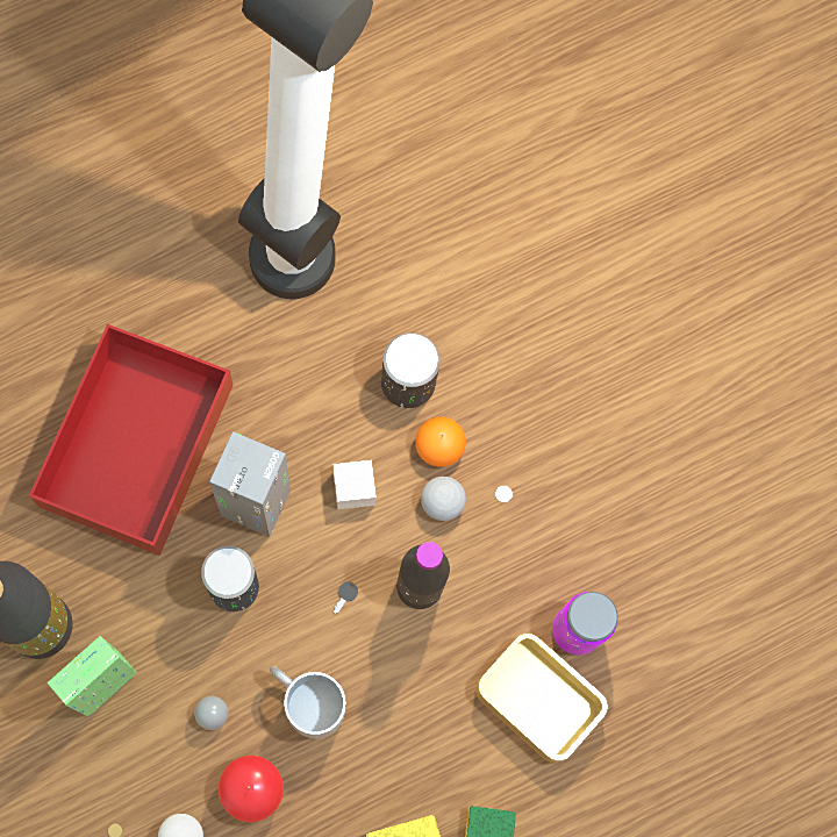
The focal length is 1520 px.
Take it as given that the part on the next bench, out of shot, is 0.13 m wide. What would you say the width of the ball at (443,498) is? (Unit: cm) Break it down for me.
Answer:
Depth ~ 197.6 cm
Edge pixels: (428, 483), (458, 513)
Apparent size = sqrt((458 - 428)**2 + (513 - 483)**2) = 42 px
True size = depth * apparent size / focal length = 197.6 * 42 / 1520 = 5.5 cm
